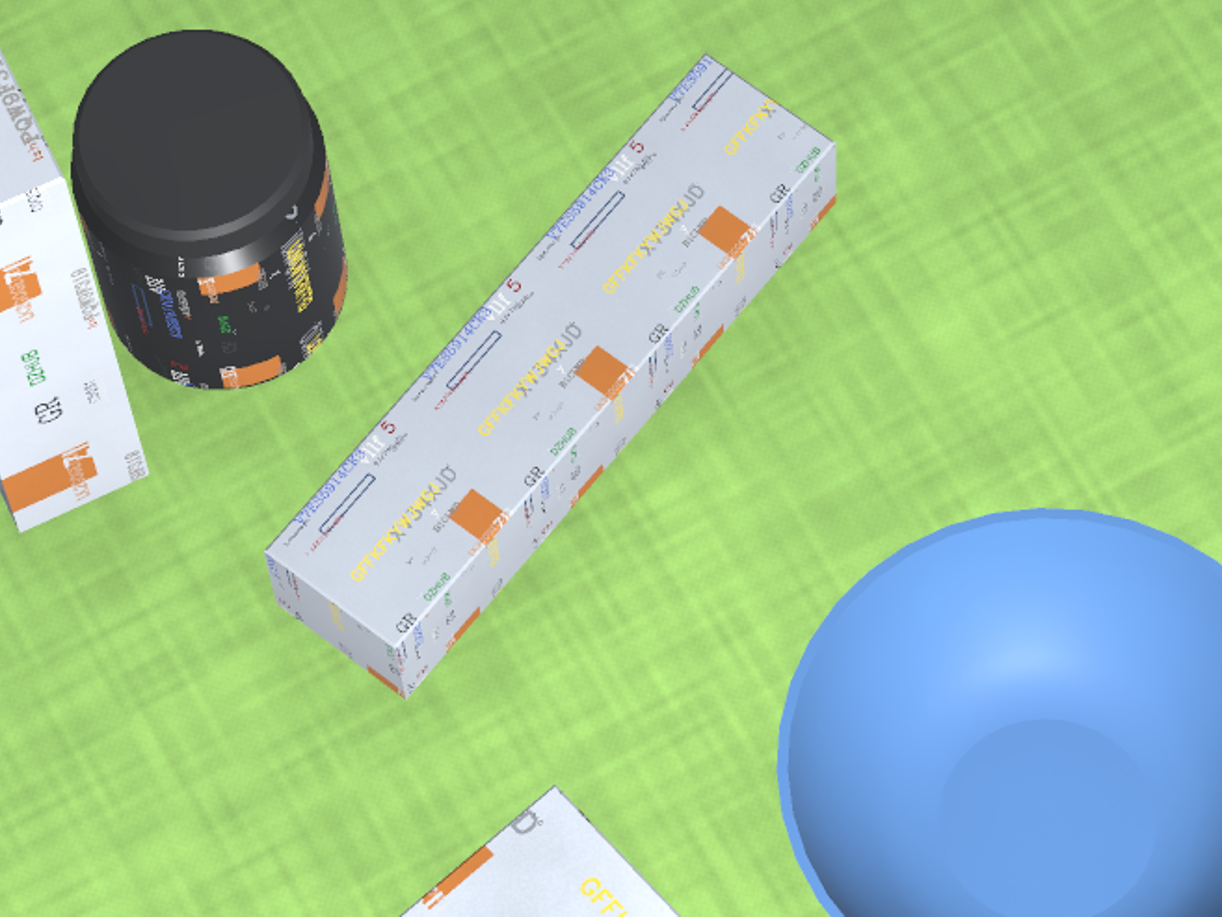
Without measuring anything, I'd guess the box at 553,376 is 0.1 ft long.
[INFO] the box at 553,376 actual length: 0.7 ft
